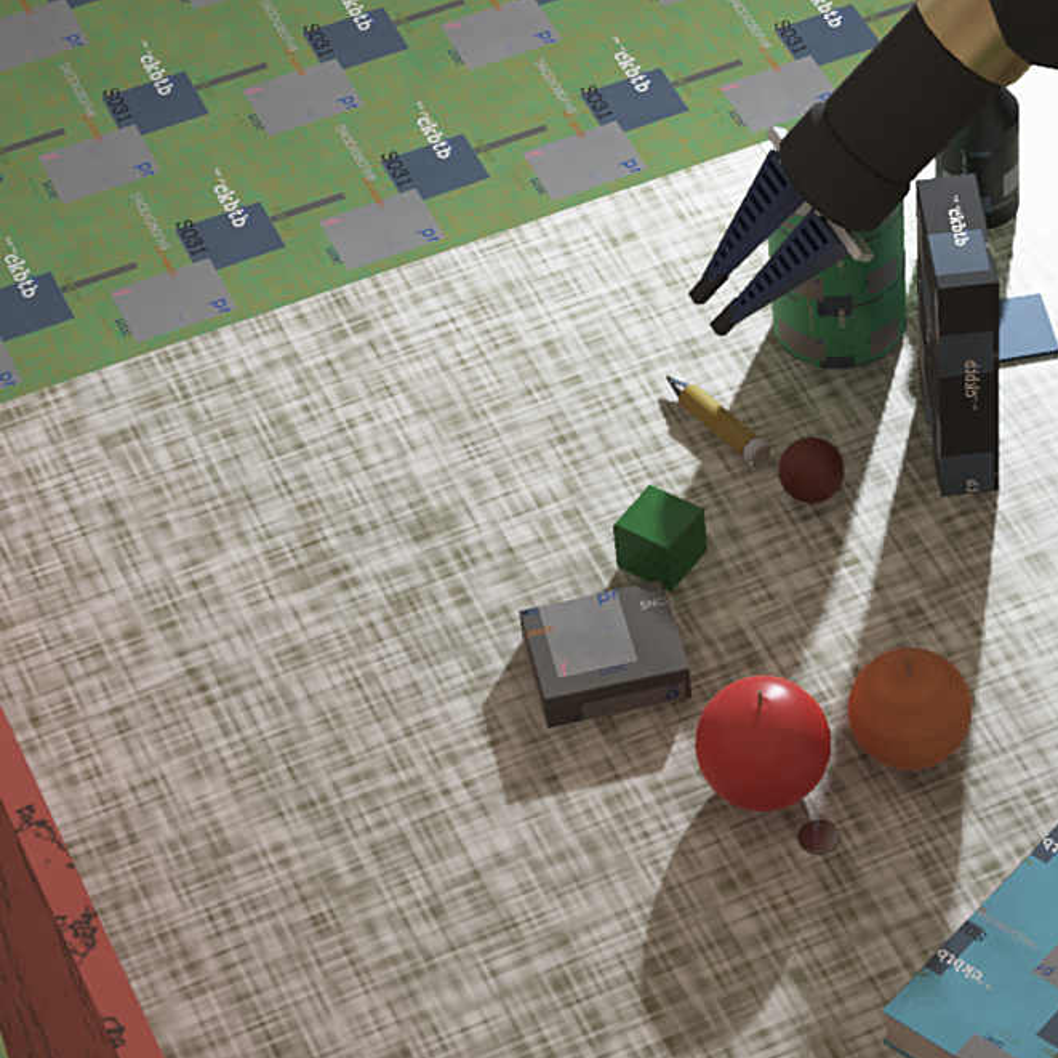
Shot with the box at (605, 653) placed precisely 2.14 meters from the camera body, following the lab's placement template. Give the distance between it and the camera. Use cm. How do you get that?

Depth ≈ 214.0 cm, as given
No estimate is needed, so the answer is 214.0 cm.
